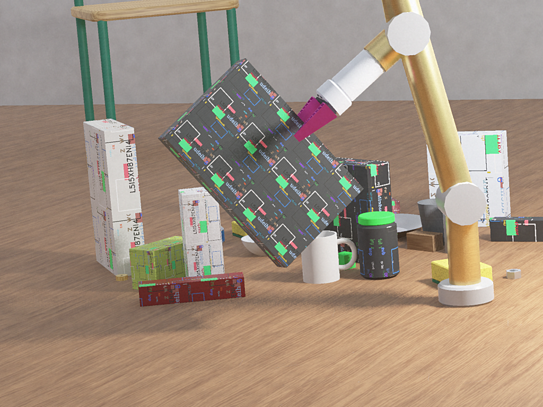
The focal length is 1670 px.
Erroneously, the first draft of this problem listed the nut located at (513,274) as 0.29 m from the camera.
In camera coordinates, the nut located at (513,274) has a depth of 3.09 m.
